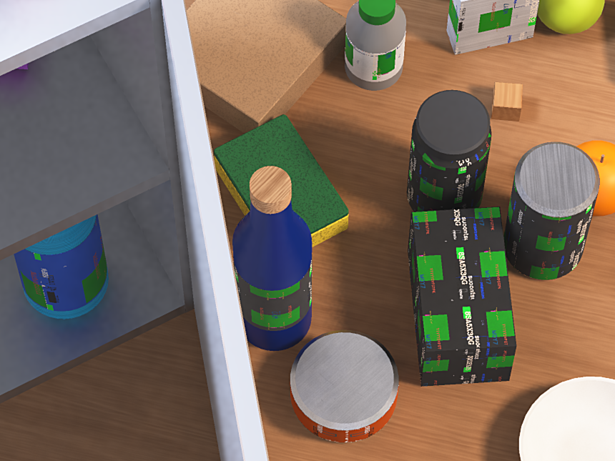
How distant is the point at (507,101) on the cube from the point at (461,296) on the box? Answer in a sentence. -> The point at (461,296) on the box and the point at (507,101) on the cube are 0.21 meters apart.
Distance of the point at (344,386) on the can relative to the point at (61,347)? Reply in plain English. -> Straight-line distance, the point at (344,386) on the can to the point at (61,347): 0.23 meters.
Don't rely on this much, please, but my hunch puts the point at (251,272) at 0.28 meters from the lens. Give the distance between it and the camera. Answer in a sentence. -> The scene depth at the point at (251,272) is 1.68 meters.
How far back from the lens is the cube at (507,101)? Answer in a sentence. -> Seen from the camera, the cube at (507,101) lies at a depth of 1.87 meters.
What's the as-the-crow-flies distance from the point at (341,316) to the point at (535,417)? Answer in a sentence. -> The segment joining the point at (341,316) and the point at (535,417) has a length of 0.18 meters.
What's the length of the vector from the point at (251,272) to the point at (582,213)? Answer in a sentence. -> A straight line from the point at (251,272) to the point at (582,213) would be 0.26 meters long.
